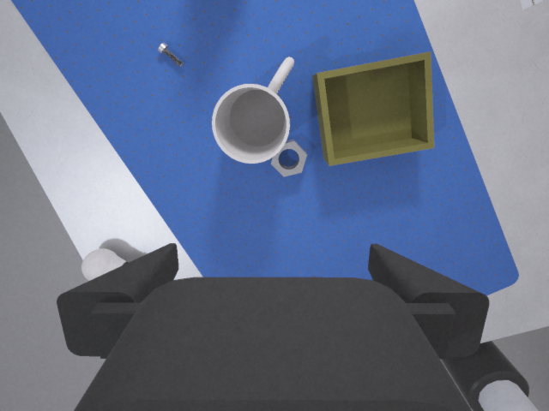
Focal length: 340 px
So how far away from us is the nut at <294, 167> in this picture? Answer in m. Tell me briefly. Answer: 0.41 metres from the camera.
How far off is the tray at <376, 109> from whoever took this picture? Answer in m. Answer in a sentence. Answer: The tray at <376, 109> sits about 0.4 metres away.
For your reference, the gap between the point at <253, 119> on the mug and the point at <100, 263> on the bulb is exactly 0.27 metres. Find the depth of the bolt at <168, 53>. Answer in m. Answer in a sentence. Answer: That's 0.39 metres.
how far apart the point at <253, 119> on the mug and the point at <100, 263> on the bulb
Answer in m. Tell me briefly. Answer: Straight line: 0.27 metres.
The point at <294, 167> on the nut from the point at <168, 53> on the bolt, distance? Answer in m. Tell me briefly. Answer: 0.2 metres
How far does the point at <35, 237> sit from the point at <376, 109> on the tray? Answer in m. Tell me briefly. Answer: 1.4 metres
